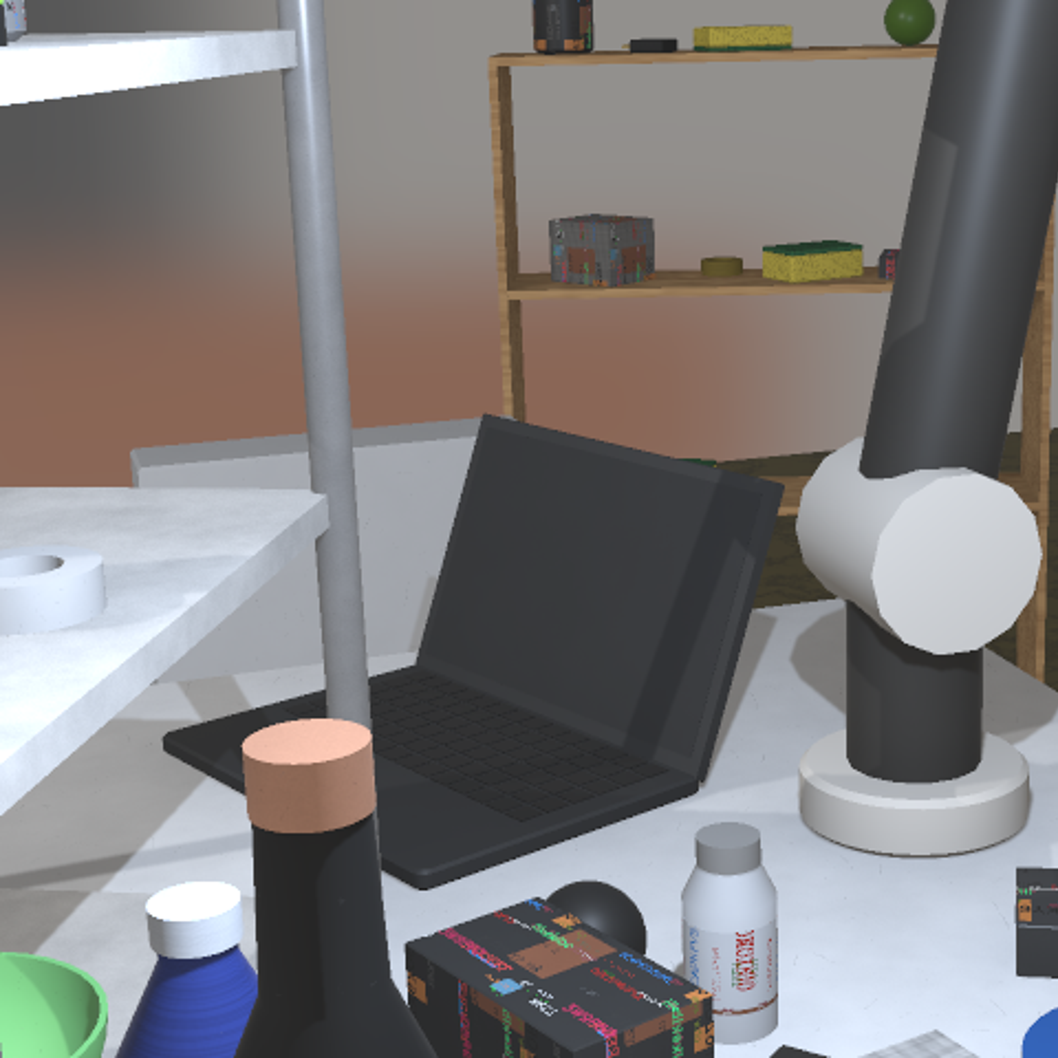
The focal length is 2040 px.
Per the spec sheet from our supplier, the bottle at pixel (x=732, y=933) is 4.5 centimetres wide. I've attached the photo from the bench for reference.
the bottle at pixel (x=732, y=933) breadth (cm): 4.5
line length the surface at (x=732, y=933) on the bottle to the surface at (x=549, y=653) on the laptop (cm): 47.2
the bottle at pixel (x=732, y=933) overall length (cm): 10.7
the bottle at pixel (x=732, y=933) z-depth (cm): 98.3
